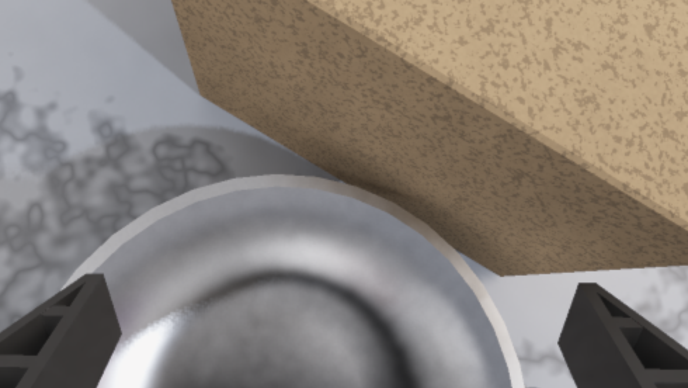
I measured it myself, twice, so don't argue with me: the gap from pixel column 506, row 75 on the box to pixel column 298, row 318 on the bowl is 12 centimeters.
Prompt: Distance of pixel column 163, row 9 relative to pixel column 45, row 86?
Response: 5.6 centimeters.

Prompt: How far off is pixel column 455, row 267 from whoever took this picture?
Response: 16.7 centimeters.

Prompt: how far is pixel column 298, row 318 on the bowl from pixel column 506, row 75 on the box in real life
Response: 12 centimeters.

